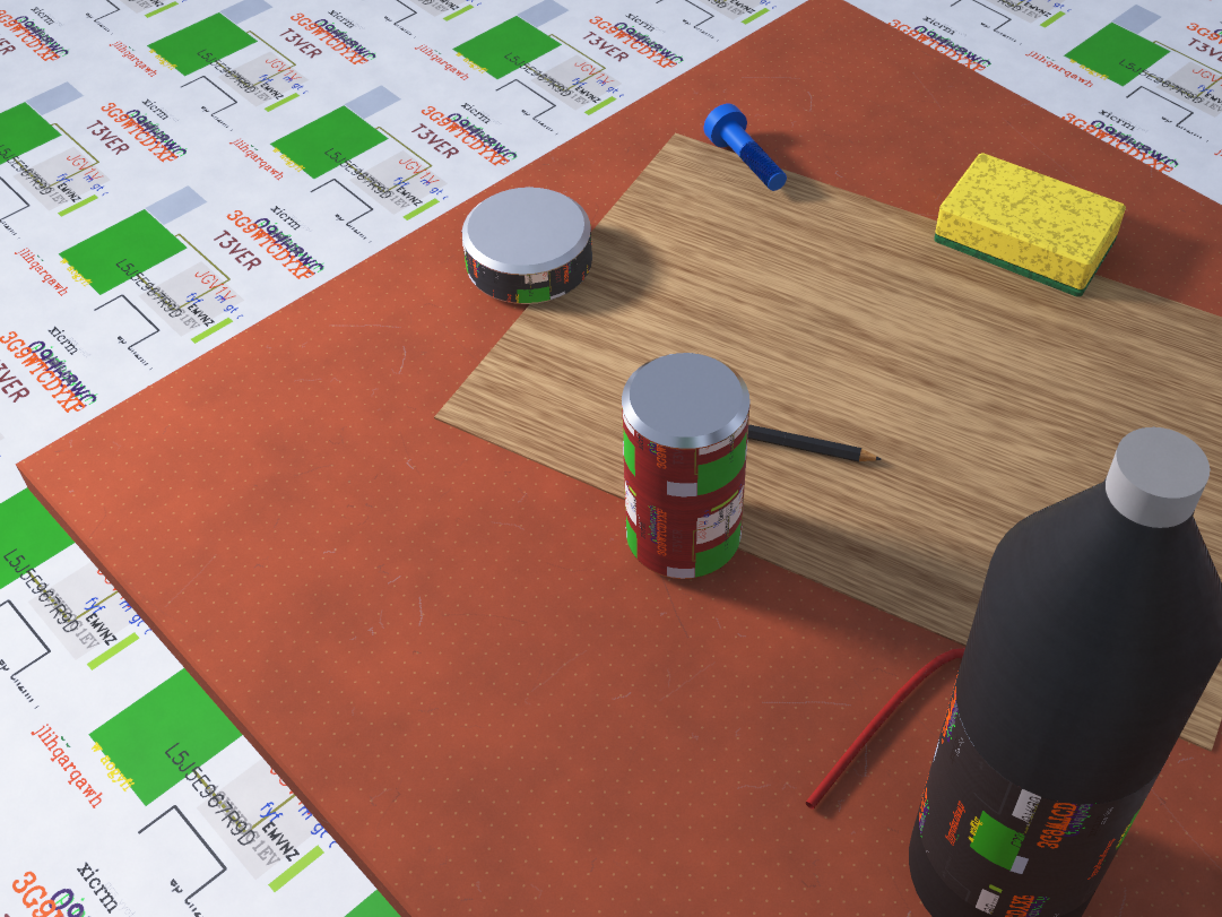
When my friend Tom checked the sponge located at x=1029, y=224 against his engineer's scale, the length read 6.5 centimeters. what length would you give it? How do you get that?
Physical size = 6.5 cm (as stated)
No estimate is needed, so the answer is 6.5 cm.
